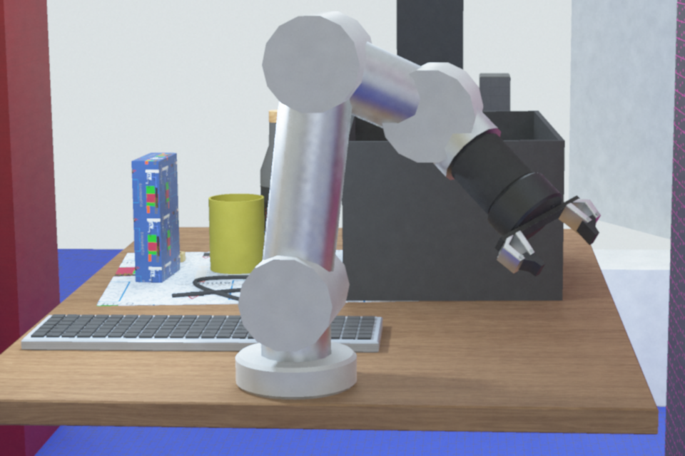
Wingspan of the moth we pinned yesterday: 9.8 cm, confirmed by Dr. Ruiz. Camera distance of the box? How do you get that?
Real size ≈ 19.0 cm
Endpoints: (153, 152), (157, 282)
Apparent size = √((157 − 153)² + (282 − 152)²) = 130 px
Focal length ≈ 1540 px
Distance = focal length × real size ÷ apparent size = 1540 × 19.0 ÷ 130 = 225.1 cm
